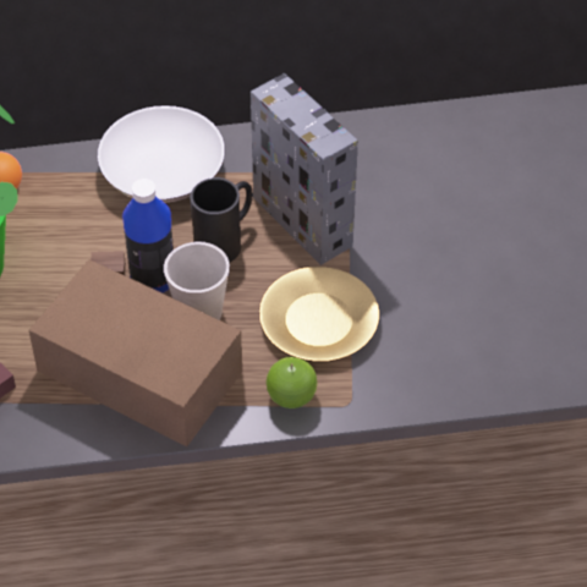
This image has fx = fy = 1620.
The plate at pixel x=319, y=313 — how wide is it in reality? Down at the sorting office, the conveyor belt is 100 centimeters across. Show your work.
Distance ≈ 214.1 cm
Opposite edges: (261, 313), (378, 313)
Size in pixels = 378 - 261 = 117 px
True size = distance × size in pixels / focal length = 214.1 × 117 / 1620 = 15.5 cm
